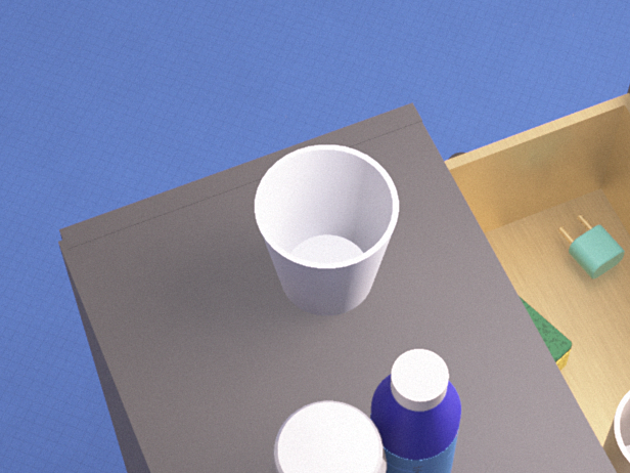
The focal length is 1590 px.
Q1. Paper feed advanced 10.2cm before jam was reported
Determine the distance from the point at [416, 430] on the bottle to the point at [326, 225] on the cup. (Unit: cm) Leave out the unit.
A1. 21.5

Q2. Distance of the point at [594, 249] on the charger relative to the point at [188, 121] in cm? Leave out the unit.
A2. 62.5

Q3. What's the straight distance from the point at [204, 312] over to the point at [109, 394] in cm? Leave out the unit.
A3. 15.2

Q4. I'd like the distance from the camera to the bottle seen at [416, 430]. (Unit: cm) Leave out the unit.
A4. 85.2

